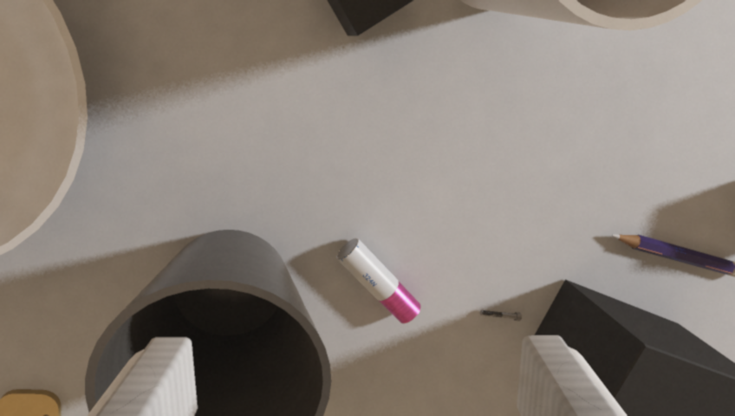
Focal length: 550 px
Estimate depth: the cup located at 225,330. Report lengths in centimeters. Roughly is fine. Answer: Roughly 27cm from the viewpoint.
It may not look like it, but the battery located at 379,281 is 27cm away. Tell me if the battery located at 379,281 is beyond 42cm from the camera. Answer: No.
